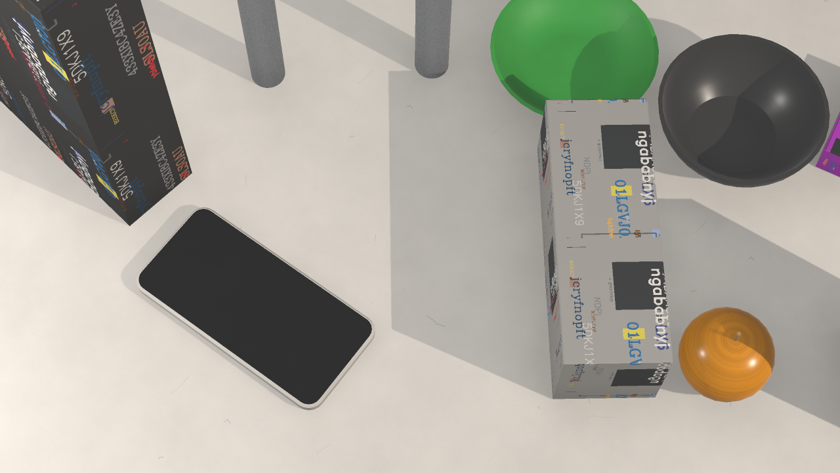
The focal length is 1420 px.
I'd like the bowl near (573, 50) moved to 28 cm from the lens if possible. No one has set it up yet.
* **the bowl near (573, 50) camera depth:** 106 cm
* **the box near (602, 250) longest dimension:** 20.1 cm
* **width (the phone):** 7.7 cm
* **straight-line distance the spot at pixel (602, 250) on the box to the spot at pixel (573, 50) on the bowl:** 20.4 cm
